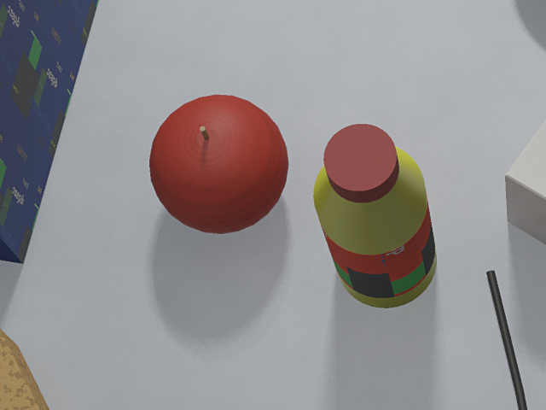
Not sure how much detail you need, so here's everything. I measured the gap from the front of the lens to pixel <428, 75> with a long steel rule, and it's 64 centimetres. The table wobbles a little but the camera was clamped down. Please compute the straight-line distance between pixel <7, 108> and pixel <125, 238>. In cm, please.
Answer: 7.4 centimetres
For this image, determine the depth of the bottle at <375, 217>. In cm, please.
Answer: 53.4 centimetres
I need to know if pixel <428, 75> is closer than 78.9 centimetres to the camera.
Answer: yes
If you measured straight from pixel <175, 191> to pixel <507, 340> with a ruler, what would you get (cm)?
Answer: 13.5 centimetres
